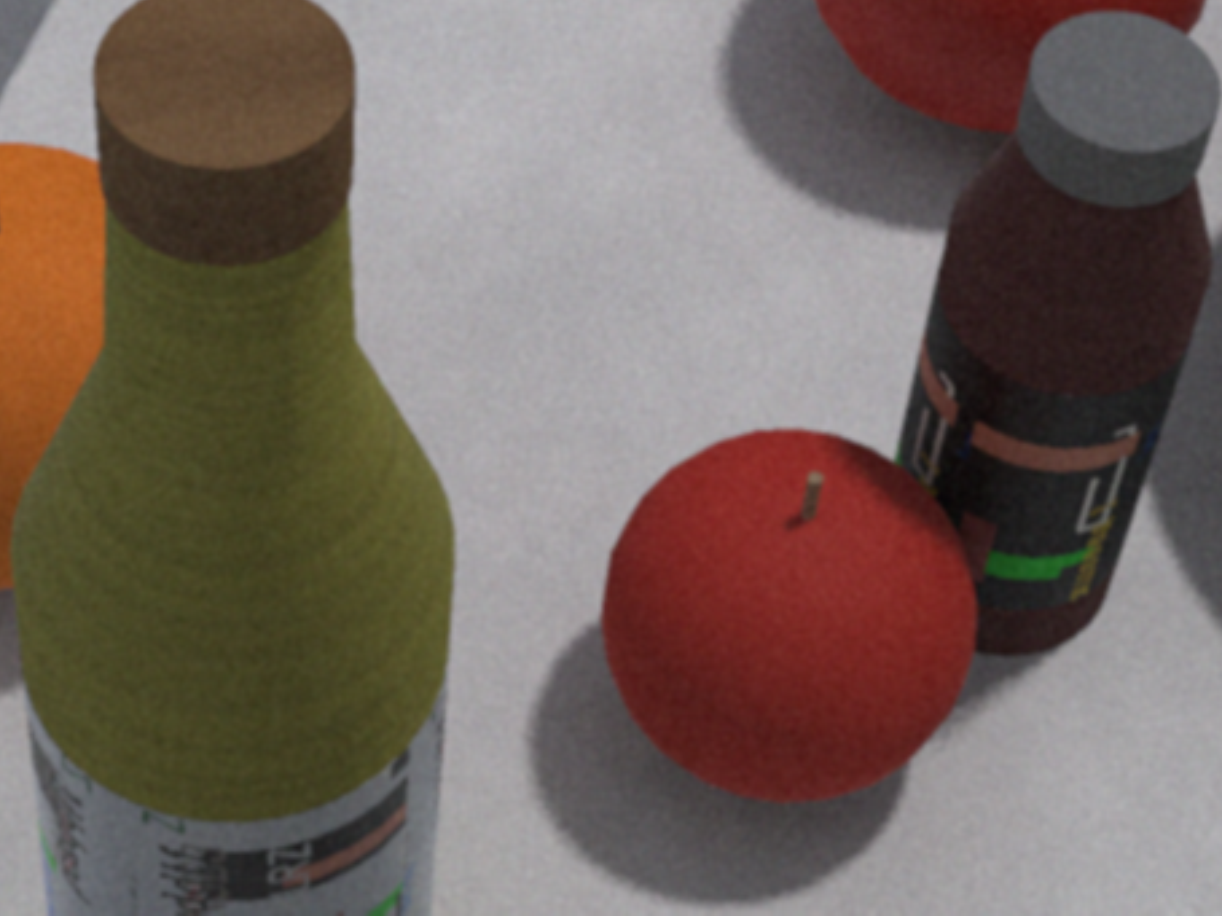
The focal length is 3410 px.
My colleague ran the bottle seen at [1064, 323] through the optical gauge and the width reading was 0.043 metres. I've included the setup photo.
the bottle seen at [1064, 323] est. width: 0.043 metres
